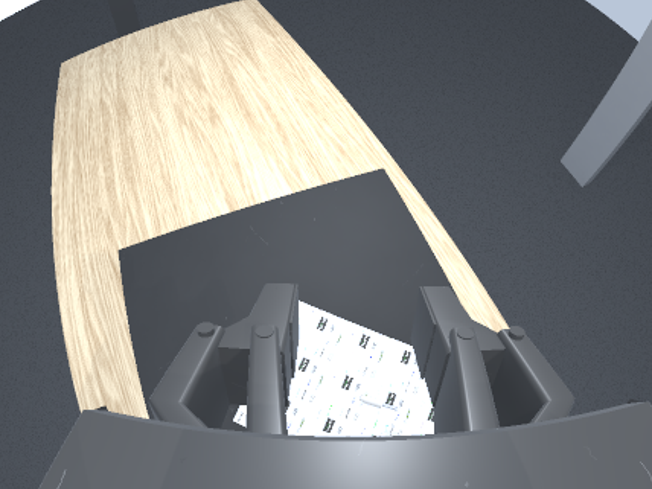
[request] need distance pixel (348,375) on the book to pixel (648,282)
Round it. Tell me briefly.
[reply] Close to 65 in.
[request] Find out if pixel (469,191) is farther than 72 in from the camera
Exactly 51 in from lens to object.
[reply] No.
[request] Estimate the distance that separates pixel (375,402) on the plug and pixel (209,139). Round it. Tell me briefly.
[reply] 17 in
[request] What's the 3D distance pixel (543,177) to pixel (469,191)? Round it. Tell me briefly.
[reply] It comes to 15 in.
